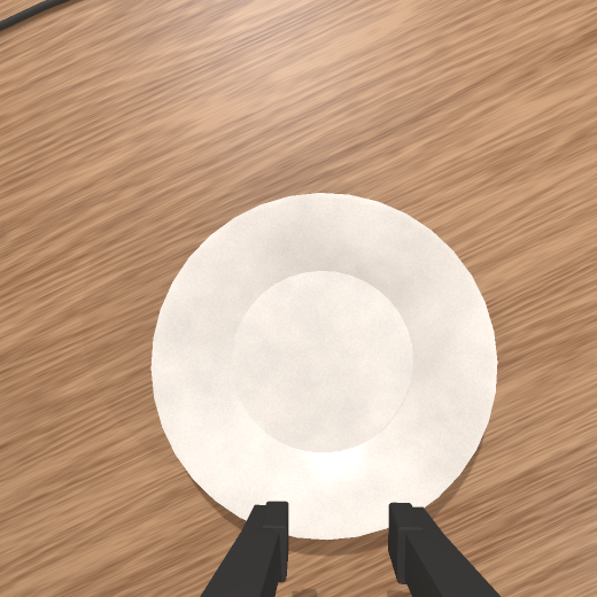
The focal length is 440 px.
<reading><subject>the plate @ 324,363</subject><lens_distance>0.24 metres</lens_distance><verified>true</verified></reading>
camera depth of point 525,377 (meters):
0.241
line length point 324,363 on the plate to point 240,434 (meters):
0.058
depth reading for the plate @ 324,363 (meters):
0.24
